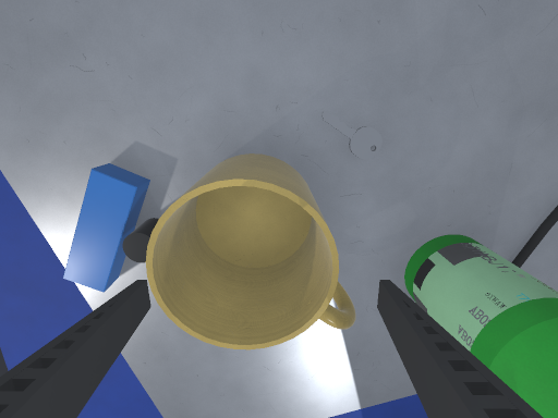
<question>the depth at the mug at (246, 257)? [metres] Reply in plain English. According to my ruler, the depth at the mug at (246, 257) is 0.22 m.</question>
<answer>Based on your figure, 0.22 m.</answer>
